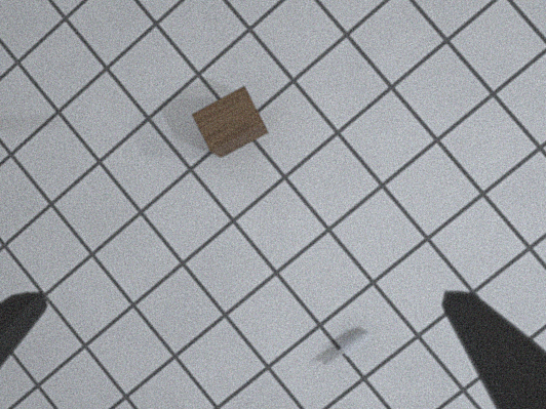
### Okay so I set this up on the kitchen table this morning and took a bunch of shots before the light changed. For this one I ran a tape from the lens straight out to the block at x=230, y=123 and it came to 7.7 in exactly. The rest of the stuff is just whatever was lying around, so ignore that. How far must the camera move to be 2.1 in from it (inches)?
5.6 in

